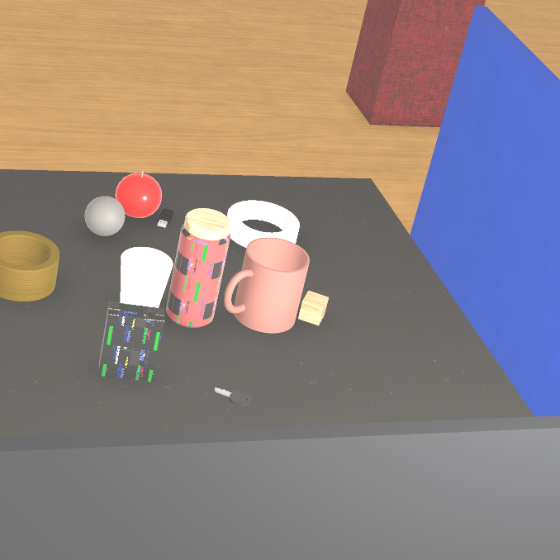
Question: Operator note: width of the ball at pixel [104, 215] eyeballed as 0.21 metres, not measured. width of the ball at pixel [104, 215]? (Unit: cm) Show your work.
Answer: Distance ≈ 201.9 cm
Endpoints: (85, 215), (124, 215)
Size in pixels = 124 − 85 = 39 px
Focal length ≈ 1440 px
Actual size = distance × size in pixels / focal length = 201.9 × 39 / 1440 = 5.5 cm
